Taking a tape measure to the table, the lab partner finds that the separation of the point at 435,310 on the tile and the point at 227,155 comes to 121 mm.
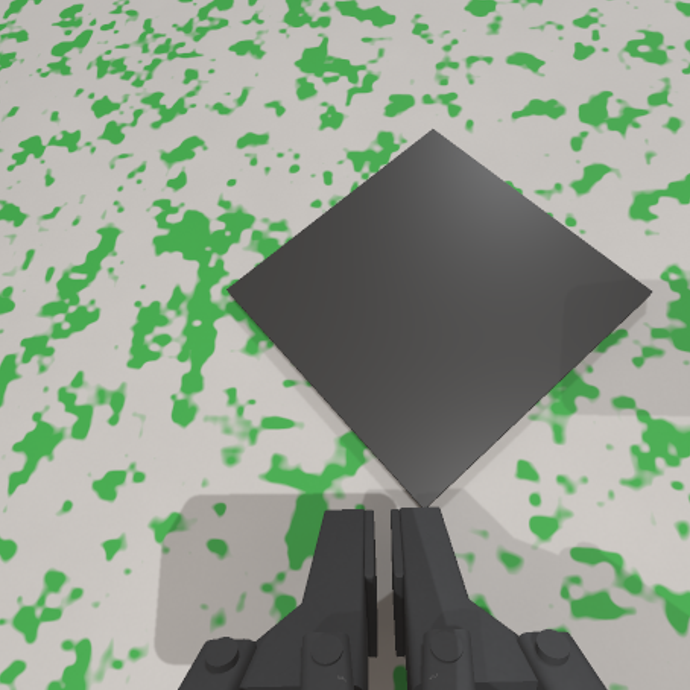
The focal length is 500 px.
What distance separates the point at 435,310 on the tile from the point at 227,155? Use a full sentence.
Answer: Taking depth into account, the point at 435,310 on the tile and the point at 227,155 are 121 mm apart.
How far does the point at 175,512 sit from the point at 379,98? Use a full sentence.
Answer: As the crow flies, the point at 379,98 to the point at 175,512 is 191 mm.
